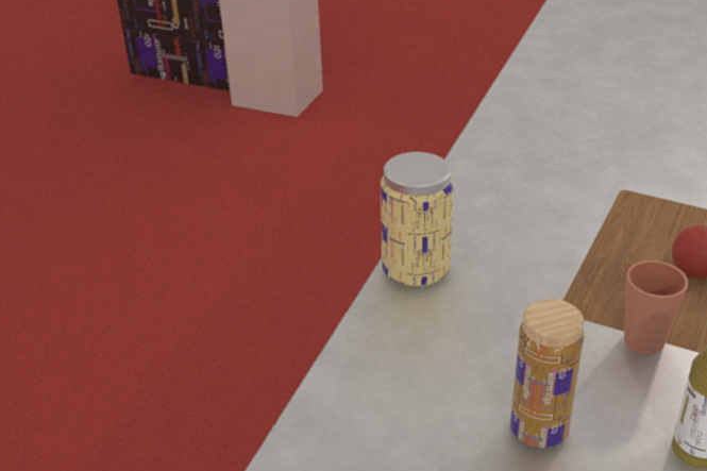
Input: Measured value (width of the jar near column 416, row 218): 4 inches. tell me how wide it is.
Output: 4 inches.
